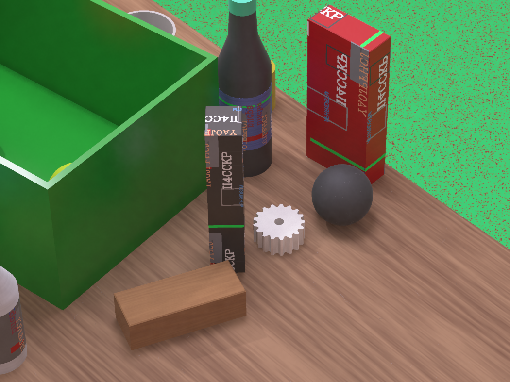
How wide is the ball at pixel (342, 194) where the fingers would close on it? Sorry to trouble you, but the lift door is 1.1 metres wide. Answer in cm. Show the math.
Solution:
Distance ≈ 188.0 cm
Edge pixels: (312, 194), (372, 194)
Size in the image = 372 − 312 = 60 px
Focal length ≈ 1750 px
True size = distance × size in the image ÷ focal length = 188.0 × 60 ÷ 1750 = 6.4 cm
